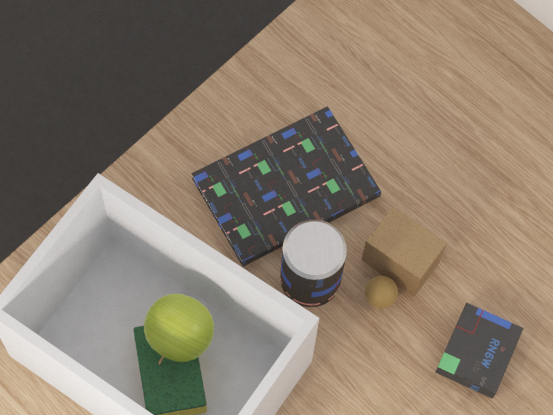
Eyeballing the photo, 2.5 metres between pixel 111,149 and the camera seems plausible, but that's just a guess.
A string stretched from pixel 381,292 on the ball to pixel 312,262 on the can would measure 0.11 metres.
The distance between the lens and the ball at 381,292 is 1.67 metres.
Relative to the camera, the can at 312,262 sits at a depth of 1.6 metres.
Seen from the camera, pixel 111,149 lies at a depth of 2.47 metres.
